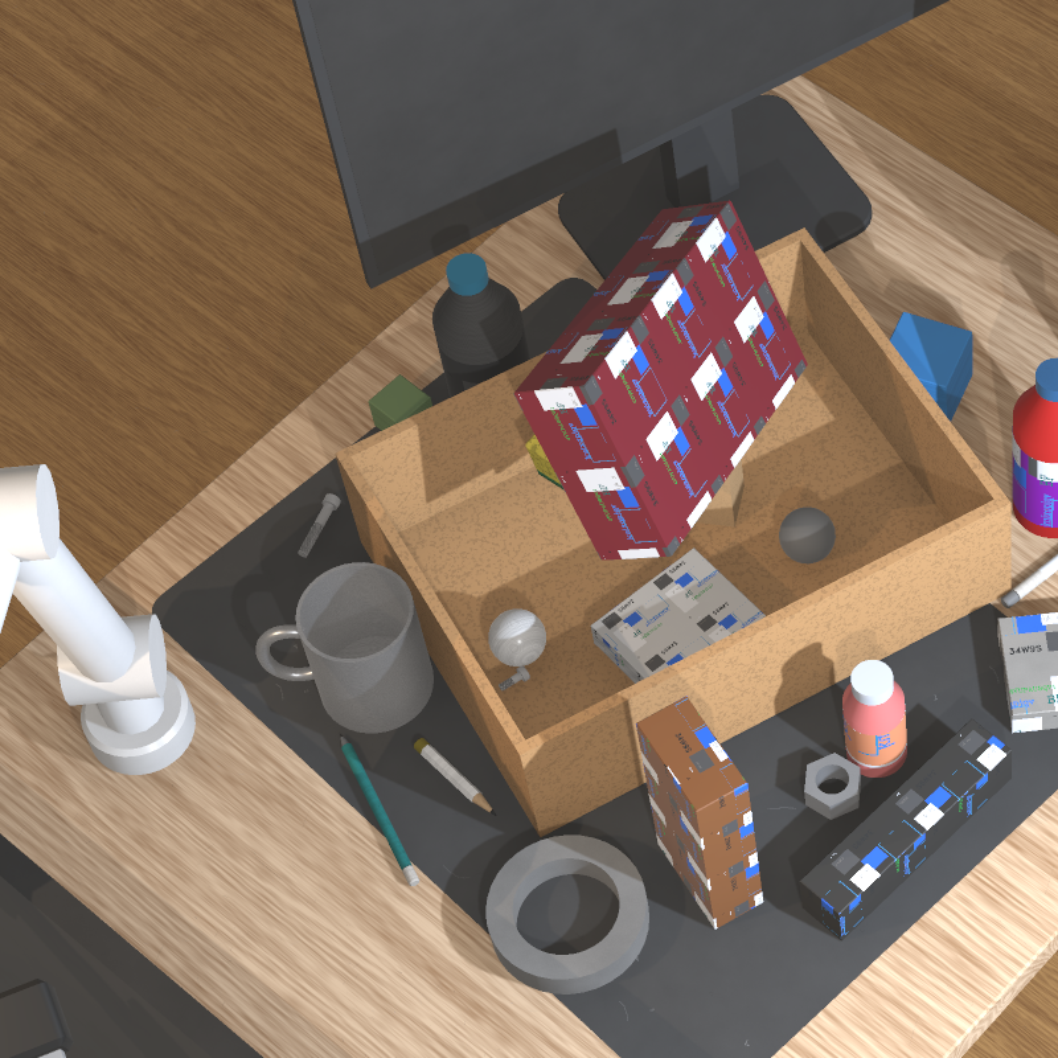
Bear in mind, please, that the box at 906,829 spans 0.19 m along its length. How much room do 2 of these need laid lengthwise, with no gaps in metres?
0.38 m

